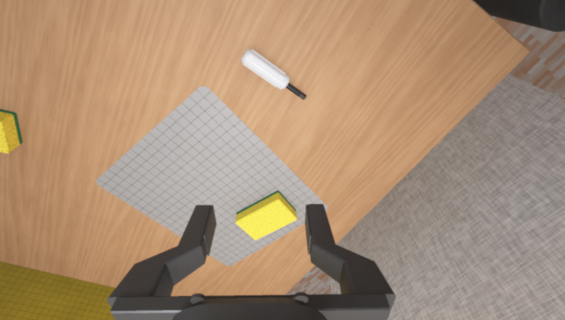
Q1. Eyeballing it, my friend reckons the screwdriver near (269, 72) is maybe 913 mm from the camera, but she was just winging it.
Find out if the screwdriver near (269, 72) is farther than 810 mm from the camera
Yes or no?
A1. no

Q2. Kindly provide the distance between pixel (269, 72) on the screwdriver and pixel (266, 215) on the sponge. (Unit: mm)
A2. 278 mm

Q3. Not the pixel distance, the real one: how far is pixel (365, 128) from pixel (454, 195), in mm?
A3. 485 mm

